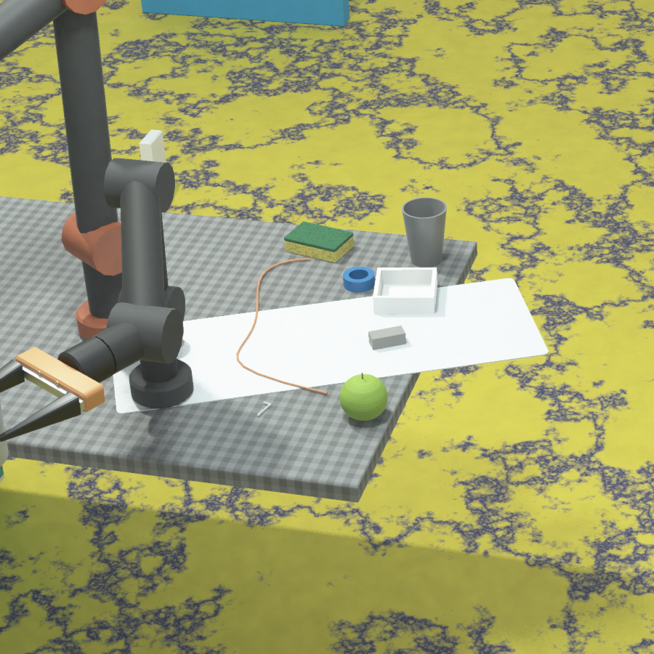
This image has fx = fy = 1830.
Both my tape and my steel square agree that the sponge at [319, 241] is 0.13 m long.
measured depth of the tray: 3.49 m
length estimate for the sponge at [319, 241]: 0.13 m
